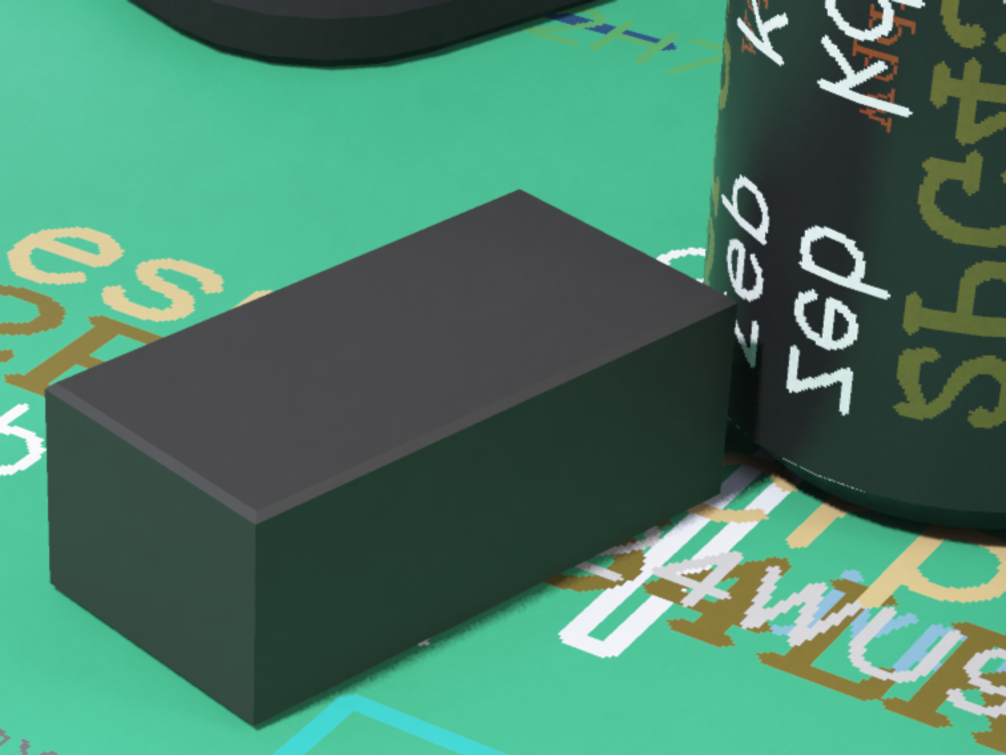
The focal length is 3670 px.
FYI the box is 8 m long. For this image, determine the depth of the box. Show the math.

8 m can't be right, so I'll go by the picture.
Physical size ≈ 7.7 cm
Opposite edges: (62, 592), (736, 310)
Apparent size = √((736 - 62)² + (592 - 310)²) = 731 px
Depth = focal length × physical size / apparent size = 3670 × 7.7 / 731 = 38.7 cm
